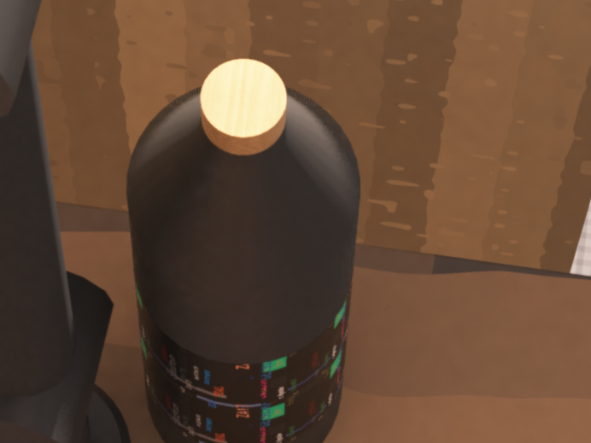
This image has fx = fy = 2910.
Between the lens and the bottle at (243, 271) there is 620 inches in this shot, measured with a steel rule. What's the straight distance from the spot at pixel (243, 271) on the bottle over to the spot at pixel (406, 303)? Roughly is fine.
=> About 10 inches
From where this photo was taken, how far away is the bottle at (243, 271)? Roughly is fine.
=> I think there's been a mix-up: it looks like 42 inches, not 620 inches.
